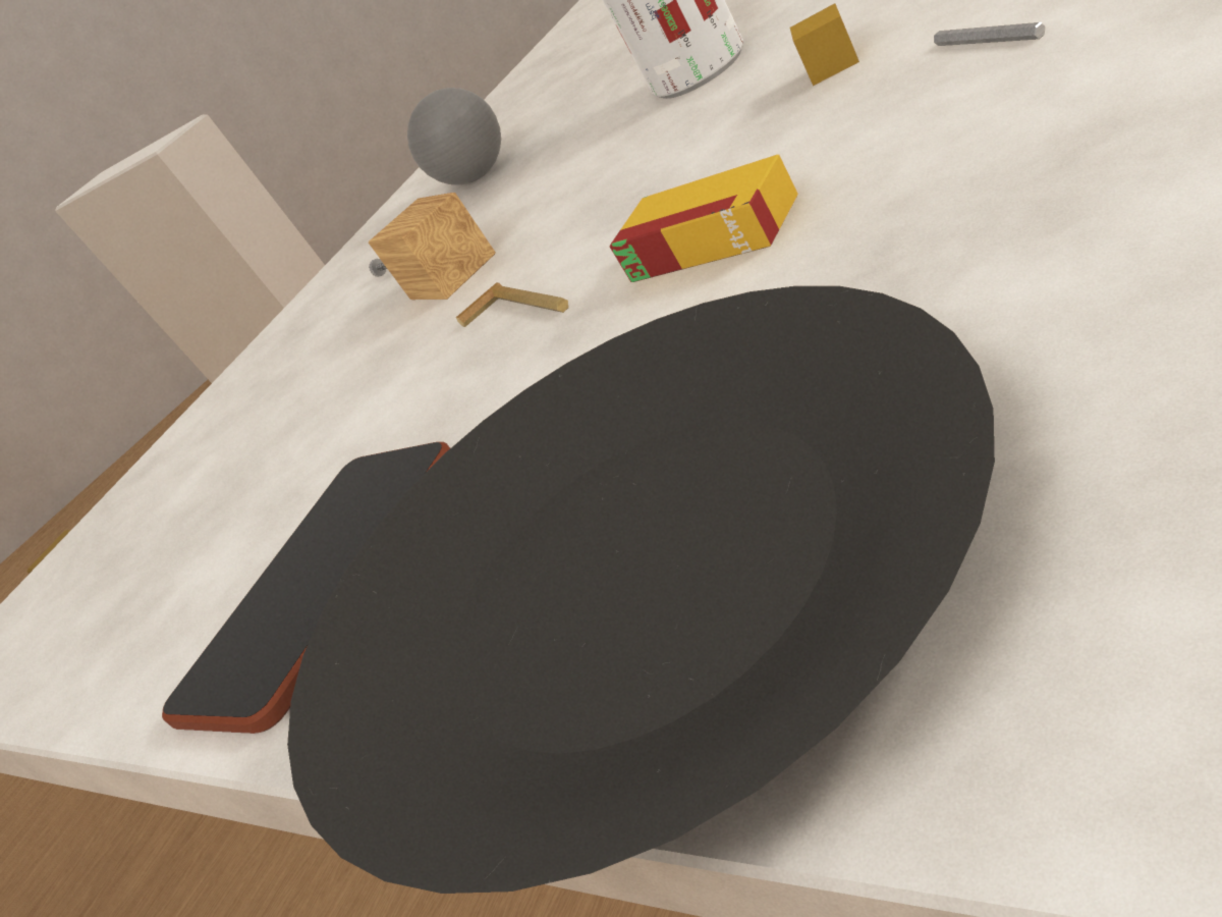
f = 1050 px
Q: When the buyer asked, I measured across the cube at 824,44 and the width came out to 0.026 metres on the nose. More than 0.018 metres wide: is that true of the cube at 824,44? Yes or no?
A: yes
